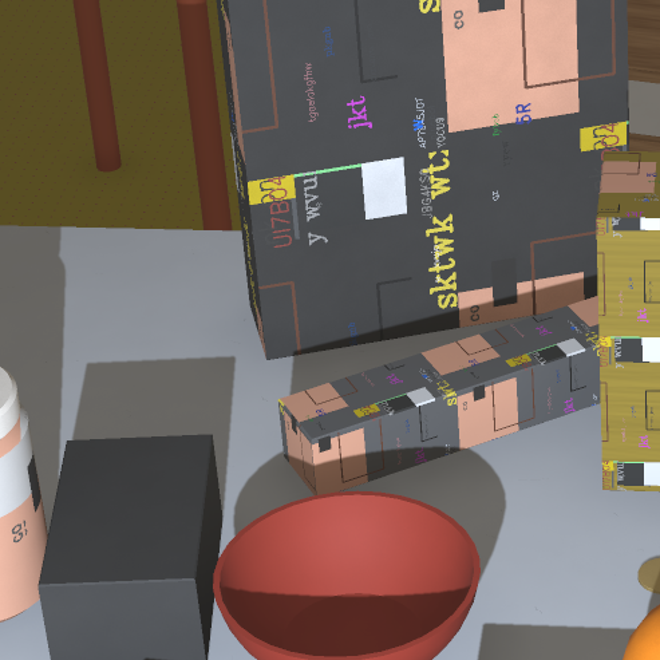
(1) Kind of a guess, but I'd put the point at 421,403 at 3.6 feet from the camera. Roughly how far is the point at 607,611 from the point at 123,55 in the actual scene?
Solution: 6.6 feet
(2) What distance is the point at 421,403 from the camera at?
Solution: 4.3 feet
